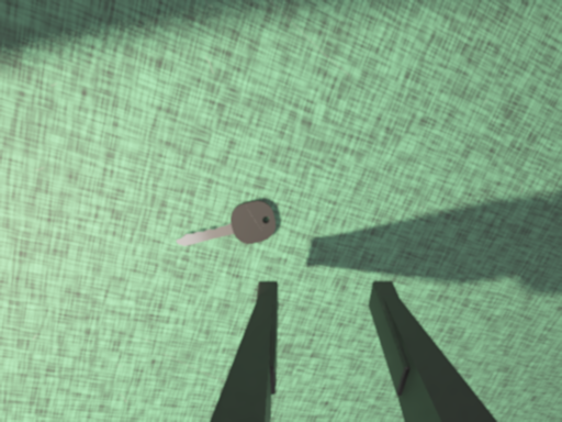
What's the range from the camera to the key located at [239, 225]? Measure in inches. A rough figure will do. Along the camera's viewing axis, the key located at [239, 225] is 6 inches out.
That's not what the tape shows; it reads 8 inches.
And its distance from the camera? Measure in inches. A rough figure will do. The key located at [239, 225] sits 8 inches from the camera.
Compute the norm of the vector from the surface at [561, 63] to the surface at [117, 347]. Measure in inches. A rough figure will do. Between the surface at [561, 63] and the surface at [117, 347], the distance is 15 inches.
